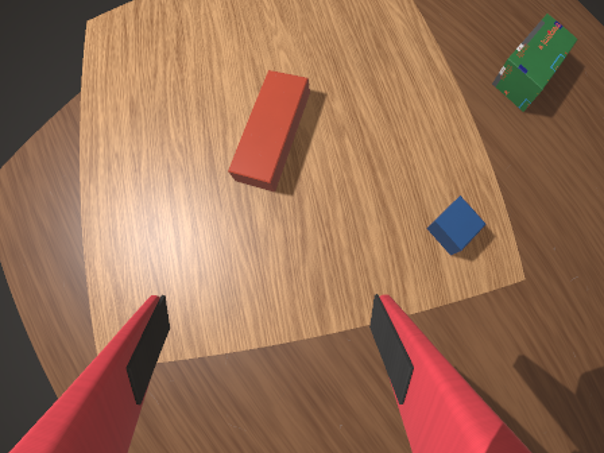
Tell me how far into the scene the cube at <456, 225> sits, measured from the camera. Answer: 298 millimeters
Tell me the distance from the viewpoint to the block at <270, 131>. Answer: 332 millimeters
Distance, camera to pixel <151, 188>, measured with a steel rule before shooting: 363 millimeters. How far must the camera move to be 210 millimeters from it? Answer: 153 millimeters
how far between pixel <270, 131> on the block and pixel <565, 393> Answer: 393 millimeters
